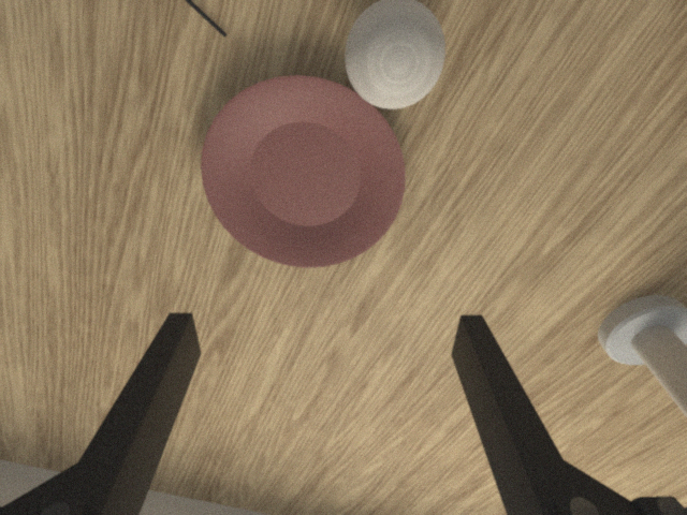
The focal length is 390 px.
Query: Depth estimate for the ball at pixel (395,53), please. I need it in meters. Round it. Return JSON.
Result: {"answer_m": 0.23}
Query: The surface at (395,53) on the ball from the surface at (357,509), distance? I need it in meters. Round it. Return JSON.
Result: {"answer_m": 0.73}
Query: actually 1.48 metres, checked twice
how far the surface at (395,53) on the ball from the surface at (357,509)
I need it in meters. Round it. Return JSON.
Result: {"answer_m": 1.48}
